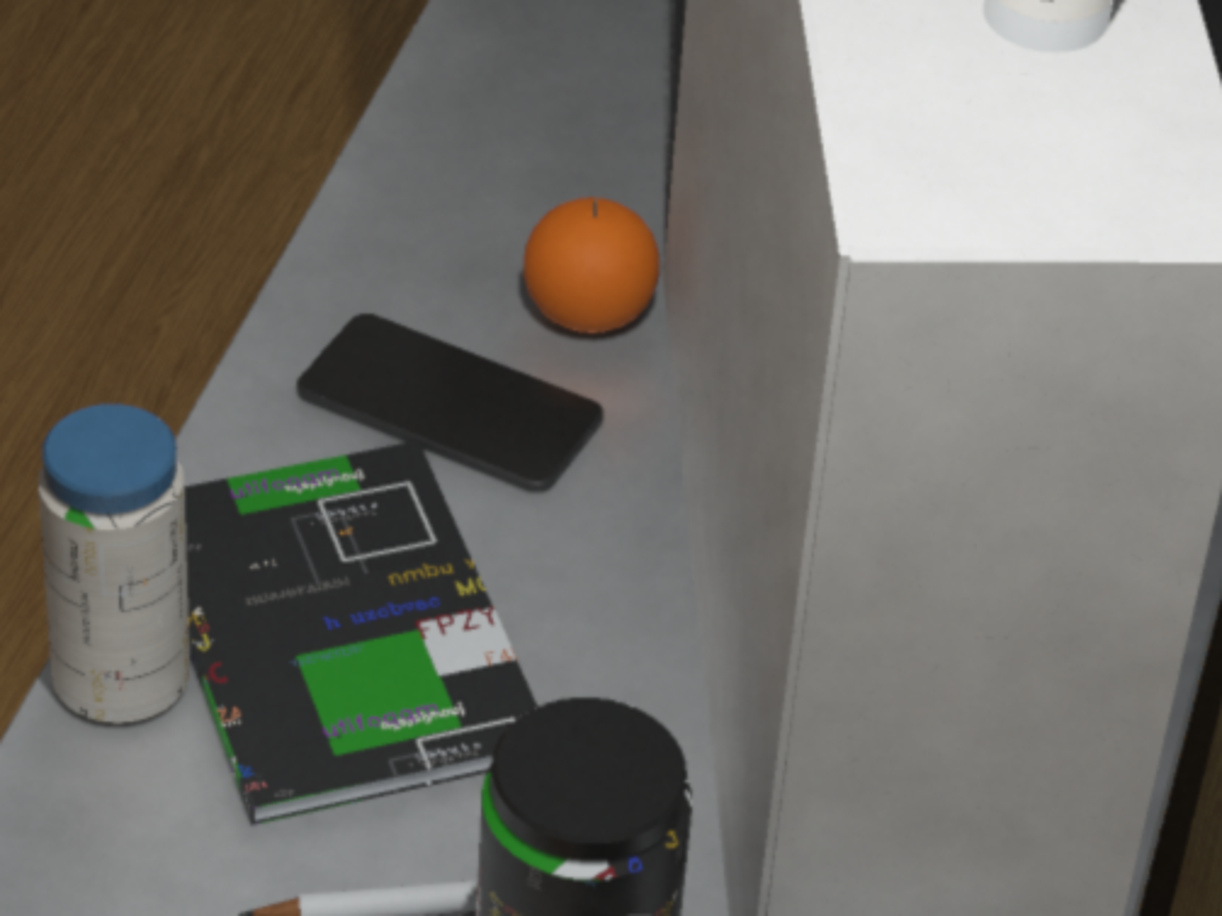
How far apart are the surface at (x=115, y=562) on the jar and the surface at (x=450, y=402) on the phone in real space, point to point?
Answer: About 29 cm.
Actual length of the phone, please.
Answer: About 15 cm.
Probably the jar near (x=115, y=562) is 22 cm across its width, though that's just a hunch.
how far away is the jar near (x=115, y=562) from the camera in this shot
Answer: About 169 cm.
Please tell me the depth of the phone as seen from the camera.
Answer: About 194 cm.
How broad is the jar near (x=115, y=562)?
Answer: About 6 cm.
